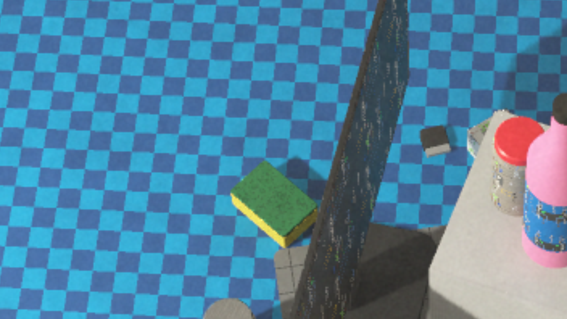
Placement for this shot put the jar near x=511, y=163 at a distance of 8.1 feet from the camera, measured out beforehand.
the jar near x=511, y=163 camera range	8.1 feet
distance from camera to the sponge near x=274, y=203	10 feet
